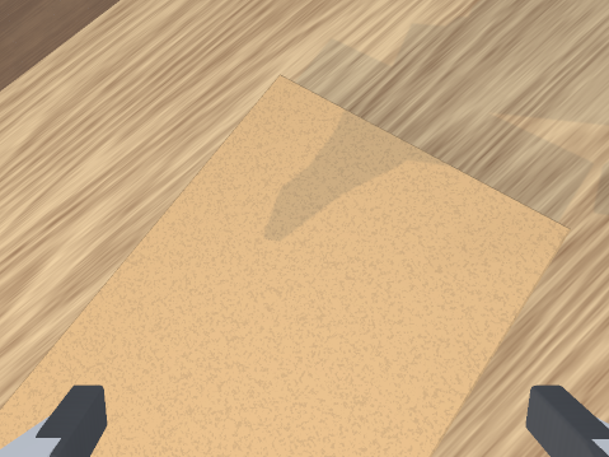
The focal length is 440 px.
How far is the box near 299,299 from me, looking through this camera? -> 6.2in
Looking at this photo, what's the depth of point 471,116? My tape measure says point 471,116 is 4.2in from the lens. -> 4.2in
